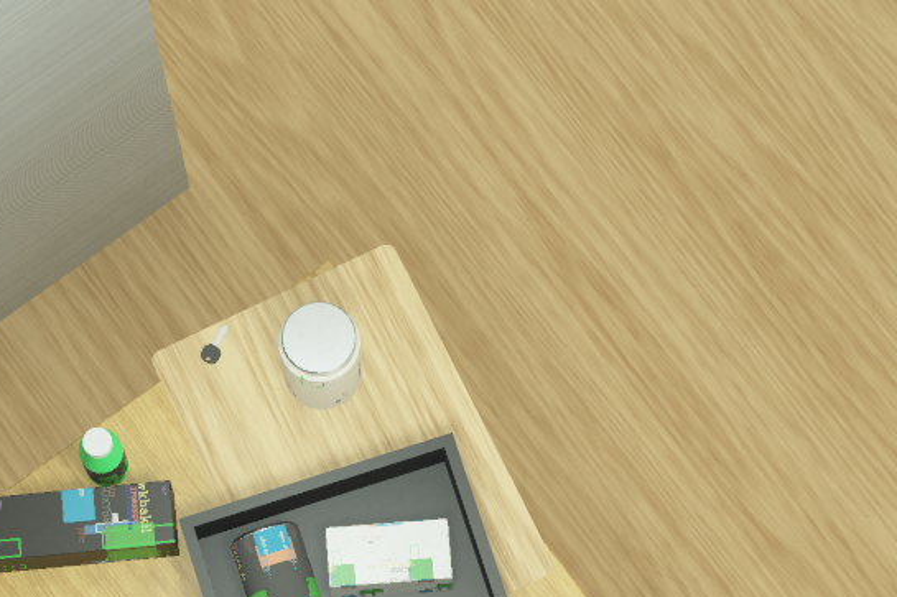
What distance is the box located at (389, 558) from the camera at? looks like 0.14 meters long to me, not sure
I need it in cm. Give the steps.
Real size ≈ 12.6 cm
Edges: (328, 563), (449, 554)
Size in pixels = √((449 - 328)² + (563 - 554)²) = 121 px
Focal length ≈ 3720 px
Depth = focal length × real size / size in pixels = 3720 × 12.6 / 121 = 387.4 cm
